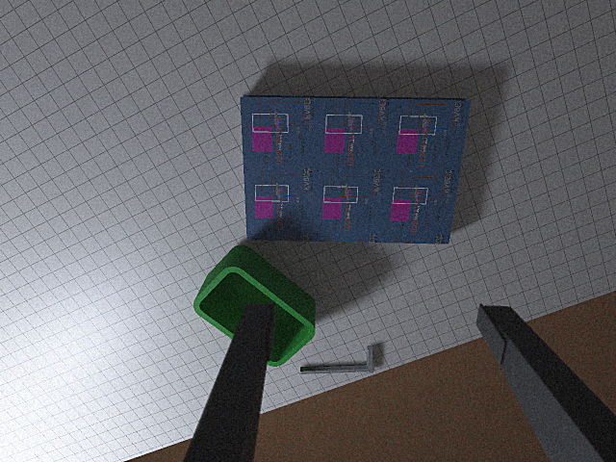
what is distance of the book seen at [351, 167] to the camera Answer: 35.7 cm
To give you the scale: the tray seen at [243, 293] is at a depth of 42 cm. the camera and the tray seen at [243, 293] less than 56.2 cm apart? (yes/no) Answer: yes
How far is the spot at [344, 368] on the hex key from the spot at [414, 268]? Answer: 13.3 cm
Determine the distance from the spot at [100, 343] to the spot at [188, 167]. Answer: 22.3 cm
